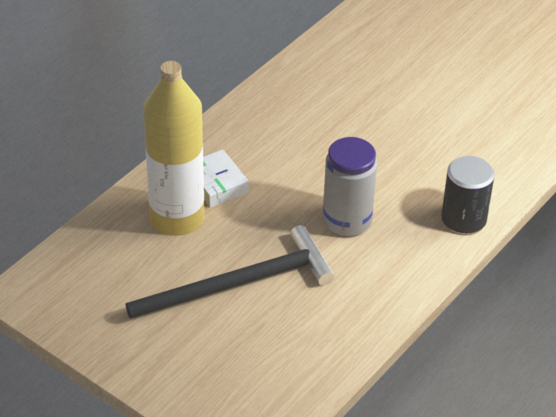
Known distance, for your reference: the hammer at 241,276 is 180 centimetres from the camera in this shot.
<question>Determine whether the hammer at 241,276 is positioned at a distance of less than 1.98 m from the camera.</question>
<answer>yes</answer>
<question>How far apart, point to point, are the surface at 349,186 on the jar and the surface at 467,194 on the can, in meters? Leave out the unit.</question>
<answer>0.14</answer>
